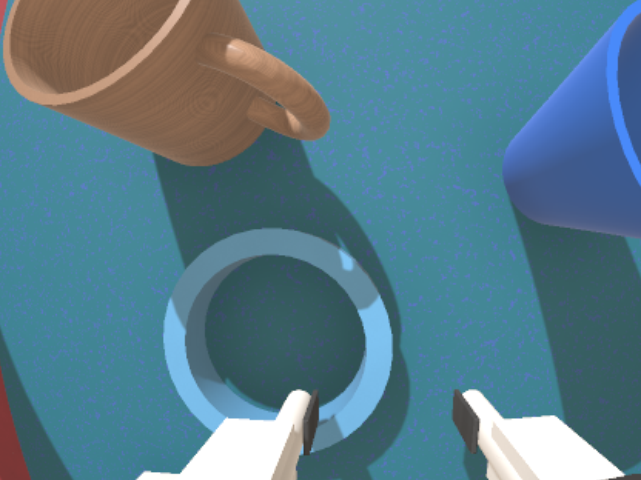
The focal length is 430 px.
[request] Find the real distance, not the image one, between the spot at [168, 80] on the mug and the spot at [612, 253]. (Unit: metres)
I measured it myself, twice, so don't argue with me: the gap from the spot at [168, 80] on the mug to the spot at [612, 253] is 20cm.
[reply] 0.2 meters
